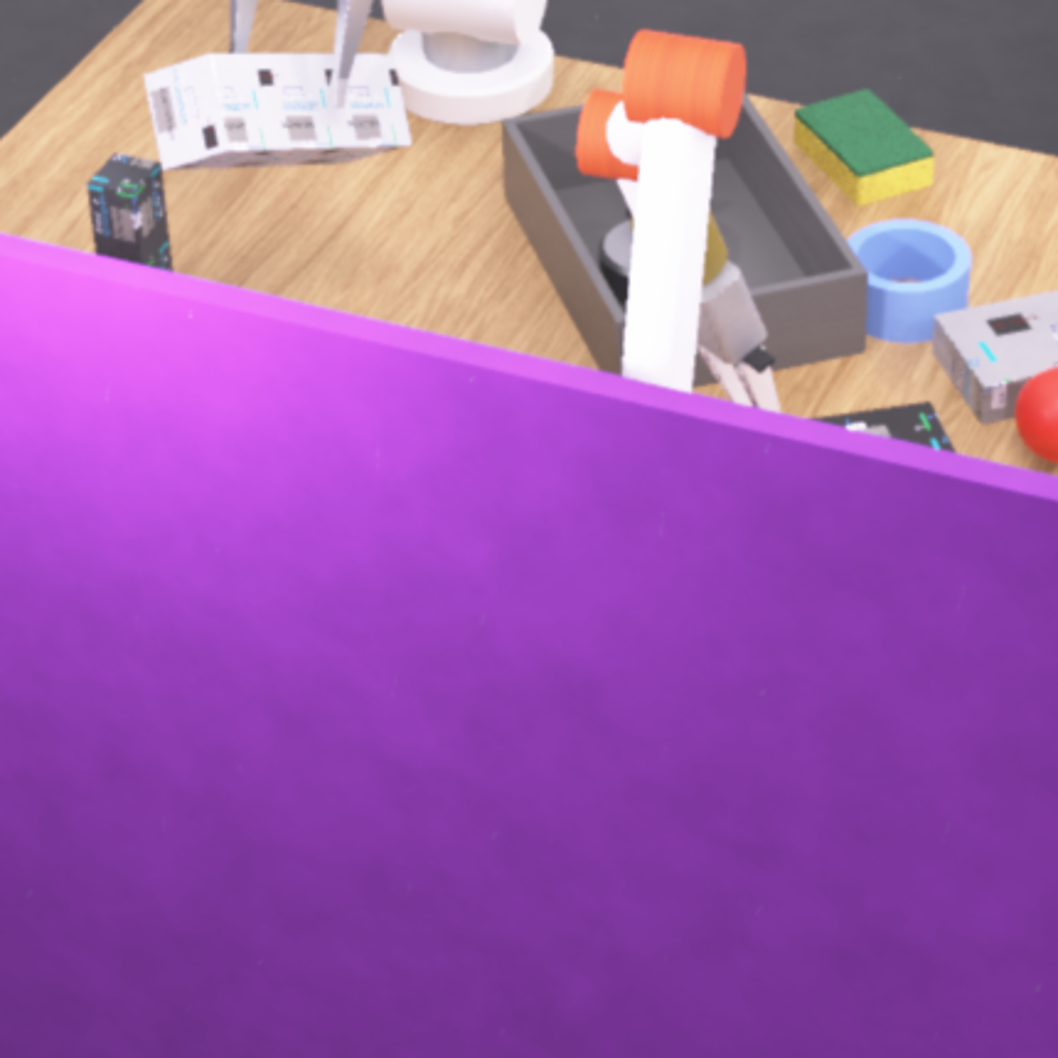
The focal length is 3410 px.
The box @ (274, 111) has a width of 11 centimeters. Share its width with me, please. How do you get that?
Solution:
Physical size ≈ 11.0 cm, as given
So the width is 11.0 cm.
